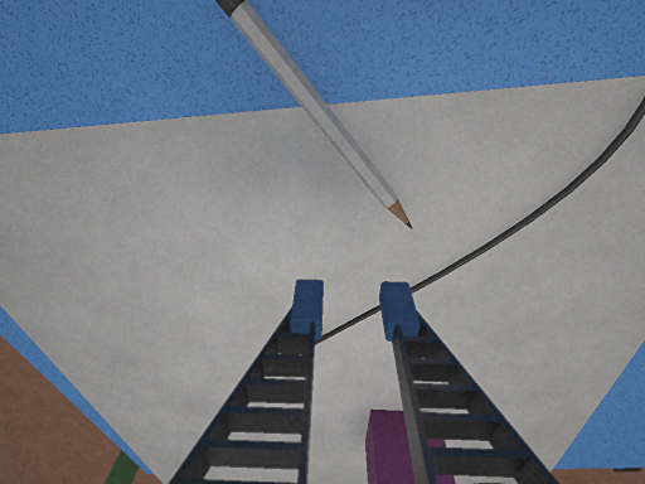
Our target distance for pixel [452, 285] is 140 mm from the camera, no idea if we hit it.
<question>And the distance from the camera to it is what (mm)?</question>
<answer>199 mm</answer>
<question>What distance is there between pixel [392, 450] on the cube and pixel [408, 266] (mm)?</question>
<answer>162 mm</answer>
